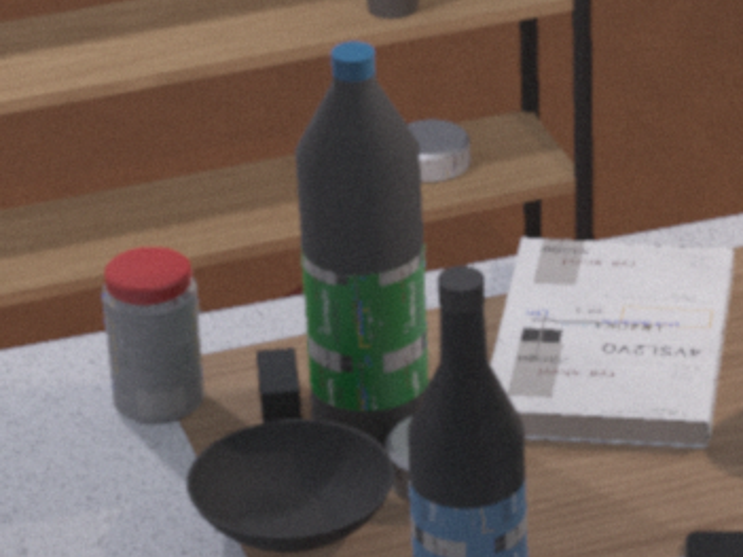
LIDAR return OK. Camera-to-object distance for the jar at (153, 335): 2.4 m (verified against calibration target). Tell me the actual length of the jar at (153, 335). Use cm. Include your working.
Depth = 240.0 cm (as stated)
Edges: (145, 246), (161, 421)
Size in pixels = √((161 − 145)² + (421 − 246)²) = 176 px
Focal length ≈ 3580 px
True size = depth × size in pixels ÷ focal length = 240.0 × 176 ÷ 3580 = 11.8 cm
